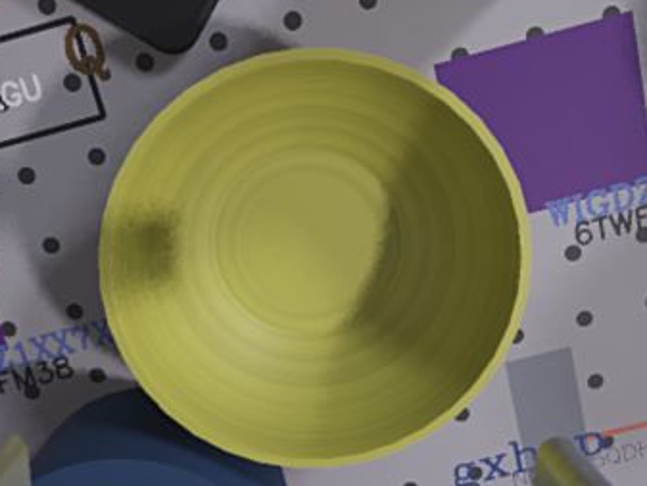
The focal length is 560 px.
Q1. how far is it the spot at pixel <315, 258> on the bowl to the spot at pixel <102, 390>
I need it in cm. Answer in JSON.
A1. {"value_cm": 9.8}

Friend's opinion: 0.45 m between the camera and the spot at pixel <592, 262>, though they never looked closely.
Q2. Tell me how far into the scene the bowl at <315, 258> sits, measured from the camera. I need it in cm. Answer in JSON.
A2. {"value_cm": 20.5}

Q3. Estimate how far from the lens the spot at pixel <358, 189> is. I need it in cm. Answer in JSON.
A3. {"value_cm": 20.1}

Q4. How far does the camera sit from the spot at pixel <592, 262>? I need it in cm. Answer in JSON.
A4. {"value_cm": 21.9}

